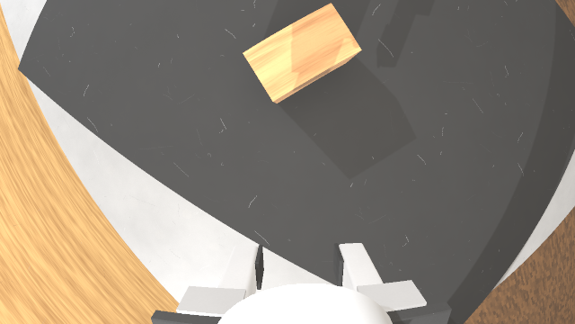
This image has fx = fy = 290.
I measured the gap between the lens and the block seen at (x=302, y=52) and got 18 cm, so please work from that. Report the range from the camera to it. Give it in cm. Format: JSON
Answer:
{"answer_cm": 18}
